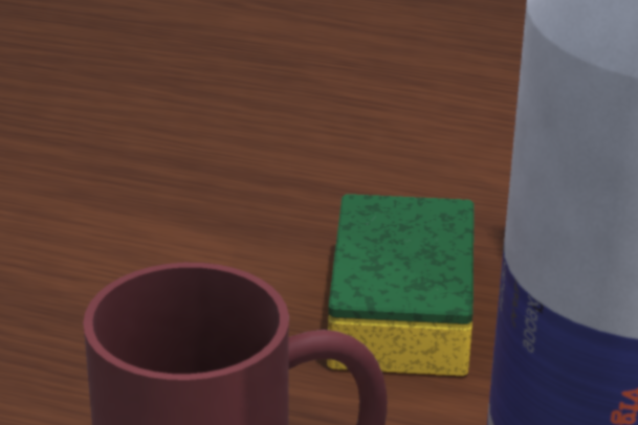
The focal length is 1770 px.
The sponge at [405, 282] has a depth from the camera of 732 mm.
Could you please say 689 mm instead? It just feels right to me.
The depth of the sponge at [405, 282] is 732 mm.
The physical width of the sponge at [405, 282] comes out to 59 mm.
